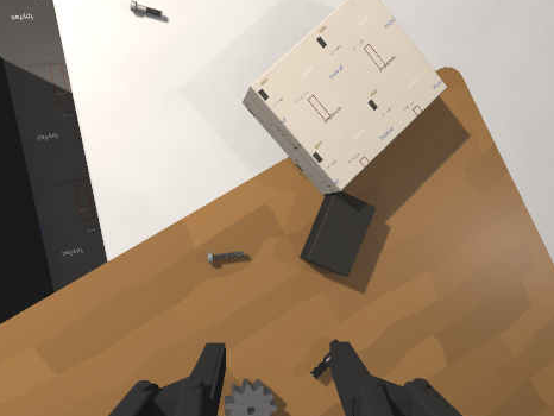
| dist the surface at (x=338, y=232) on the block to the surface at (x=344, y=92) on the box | 11.2 centimeters |
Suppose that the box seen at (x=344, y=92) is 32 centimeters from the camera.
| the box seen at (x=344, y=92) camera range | 32 centimeters |
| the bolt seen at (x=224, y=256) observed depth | 33.2 centimeters |
